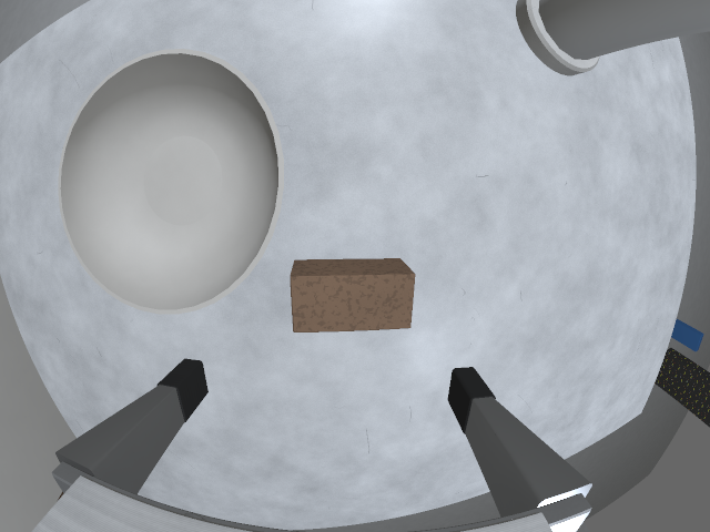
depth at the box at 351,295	0.189 meters
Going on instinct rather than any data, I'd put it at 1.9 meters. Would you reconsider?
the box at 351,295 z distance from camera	0.189 meters
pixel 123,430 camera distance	0.06 meters
